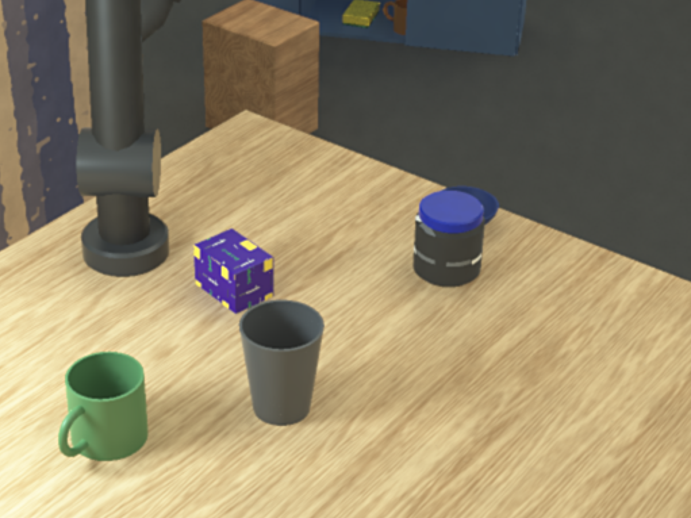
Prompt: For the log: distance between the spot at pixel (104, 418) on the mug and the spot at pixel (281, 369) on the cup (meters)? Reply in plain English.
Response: Close to 0.2 m.

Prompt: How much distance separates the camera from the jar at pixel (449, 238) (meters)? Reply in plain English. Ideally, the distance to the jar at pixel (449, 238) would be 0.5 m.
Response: About 1.7 m from the camera.

